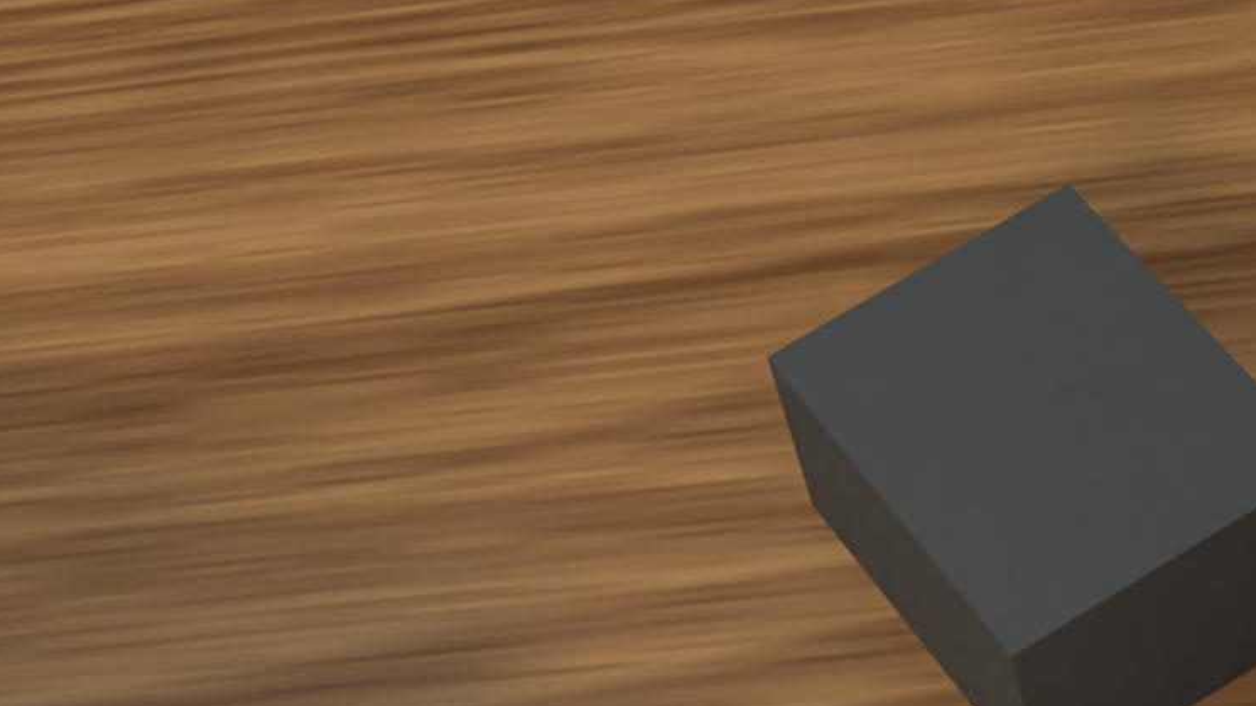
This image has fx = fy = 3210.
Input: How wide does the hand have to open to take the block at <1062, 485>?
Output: 6.4 cm
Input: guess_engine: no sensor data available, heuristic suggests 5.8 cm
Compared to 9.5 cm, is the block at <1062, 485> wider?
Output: No
